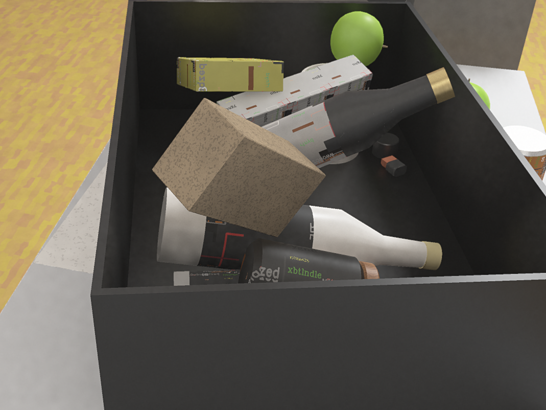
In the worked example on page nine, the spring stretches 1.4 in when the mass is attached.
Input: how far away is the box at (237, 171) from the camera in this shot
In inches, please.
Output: 23.2 in
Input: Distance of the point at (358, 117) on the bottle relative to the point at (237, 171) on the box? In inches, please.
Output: 6.3 in
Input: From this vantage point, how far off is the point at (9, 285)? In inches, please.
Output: 76 in
